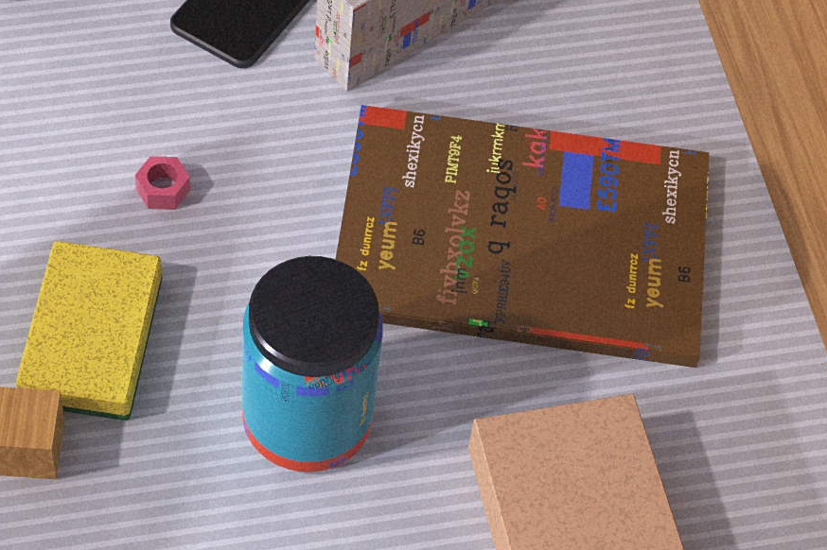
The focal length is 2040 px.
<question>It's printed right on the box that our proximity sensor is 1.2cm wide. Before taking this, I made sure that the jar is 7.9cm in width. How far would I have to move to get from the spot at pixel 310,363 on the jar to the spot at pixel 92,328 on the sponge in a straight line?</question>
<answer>19.1cm</answer>
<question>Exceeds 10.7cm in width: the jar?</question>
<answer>no</answer>
